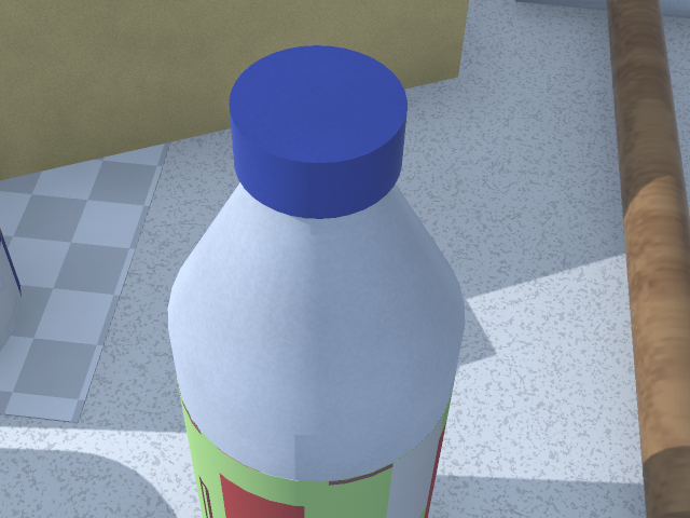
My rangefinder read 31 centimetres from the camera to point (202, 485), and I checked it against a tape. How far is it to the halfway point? 15.5 centimetres
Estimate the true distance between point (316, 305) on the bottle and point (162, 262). 28.3 centimetres
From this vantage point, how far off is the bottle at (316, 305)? 23.5 centimetres
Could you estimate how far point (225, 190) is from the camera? 53.8 centimetres
